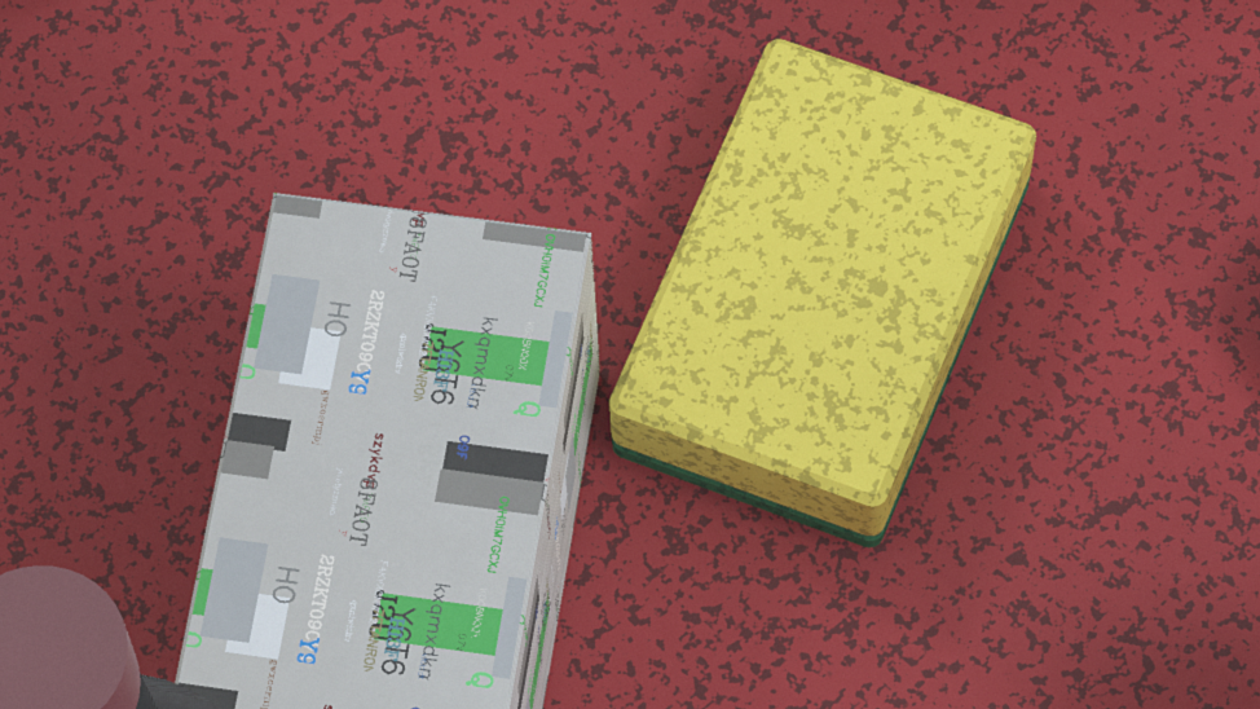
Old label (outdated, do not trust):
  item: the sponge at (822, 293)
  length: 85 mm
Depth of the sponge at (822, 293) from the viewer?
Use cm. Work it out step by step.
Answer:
Physical size ~ 10.1 cm
Endpoints: (734, 498), (906, 83)
Size in the image = sqrt((906 - 734)**2 + (498 - 83)**2) = 449 px
Focal length ~ 4400 px
Depth = focal length * physical size / size in the image = 4400 * 10.1 / 449 = 99.0 cm
